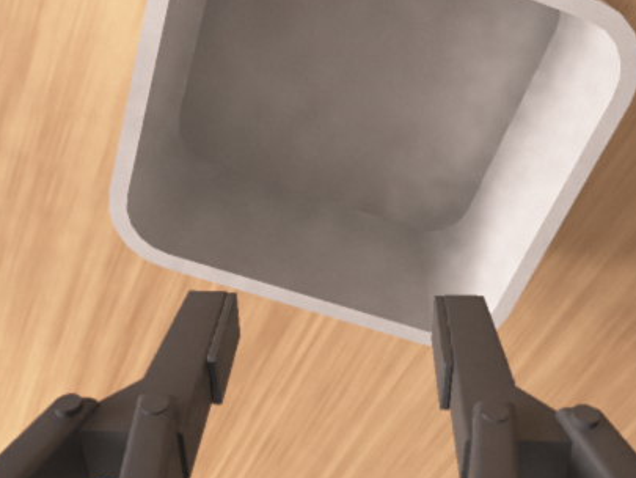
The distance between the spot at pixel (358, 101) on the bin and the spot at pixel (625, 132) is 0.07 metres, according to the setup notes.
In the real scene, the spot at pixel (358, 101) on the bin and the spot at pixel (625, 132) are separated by 0.07 metres, point to point.
